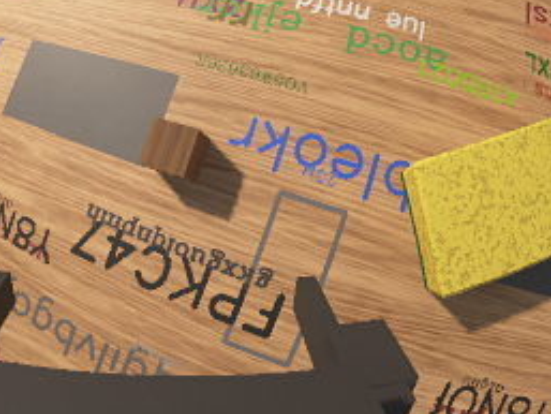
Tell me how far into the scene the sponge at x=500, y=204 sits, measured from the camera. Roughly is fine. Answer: Roughly 0.21 meters.
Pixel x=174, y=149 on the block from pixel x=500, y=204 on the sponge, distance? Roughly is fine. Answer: Roughly 0.18 meters.
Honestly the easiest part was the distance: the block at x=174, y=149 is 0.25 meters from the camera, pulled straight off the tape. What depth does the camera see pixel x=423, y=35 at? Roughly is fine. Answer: Roughly 0.27 meters.
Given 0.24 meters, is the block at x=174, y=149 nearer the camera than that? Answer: No.
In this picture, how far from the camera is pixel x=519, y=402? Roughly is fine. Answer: Roughly 0.25 meters.
